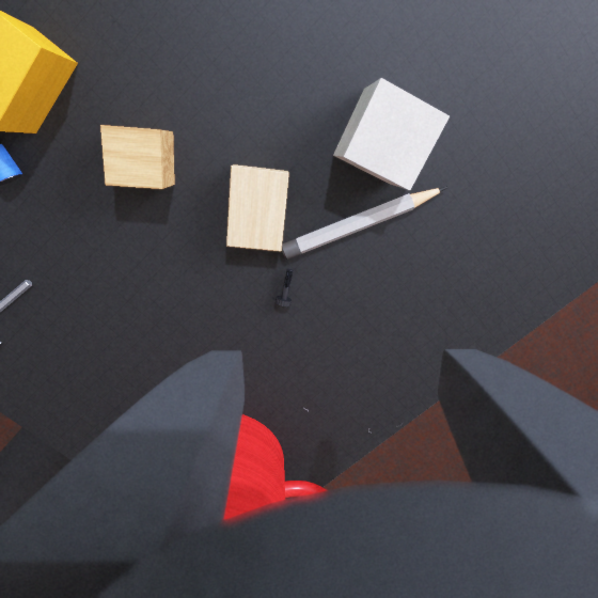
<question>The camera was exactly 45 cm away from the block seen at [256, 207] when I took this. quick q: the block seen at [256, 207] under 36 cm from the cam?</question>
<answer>no</answer>
